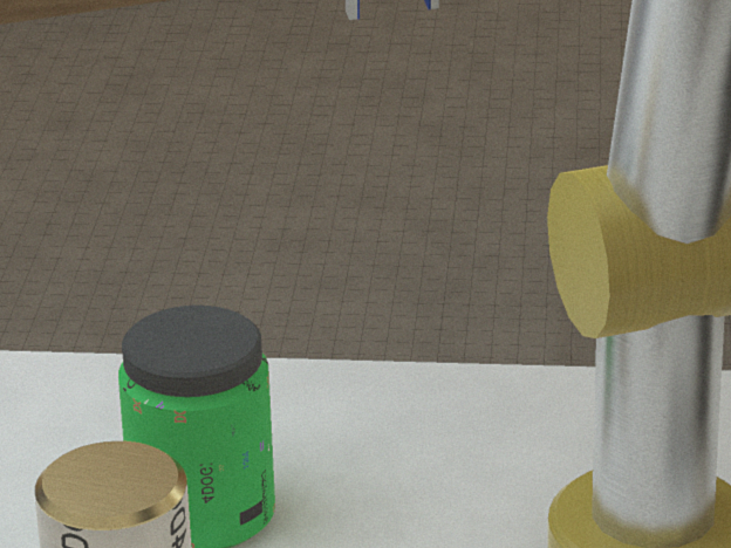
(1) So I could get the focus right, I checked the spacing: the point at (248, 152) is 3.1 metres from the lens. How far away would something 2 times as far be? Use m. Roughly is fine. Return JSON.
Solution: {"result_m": 6.2}
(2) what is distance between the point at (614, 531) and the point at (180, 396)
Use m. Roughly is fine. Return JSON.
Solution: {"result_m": 0.2}
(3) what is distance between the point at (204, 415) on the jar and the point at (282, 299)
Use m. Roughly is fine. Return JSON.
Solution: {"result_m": 1.5}
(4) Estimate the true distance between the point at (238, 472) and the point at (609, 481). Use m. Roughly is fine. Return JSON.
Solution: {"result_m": 0.2}
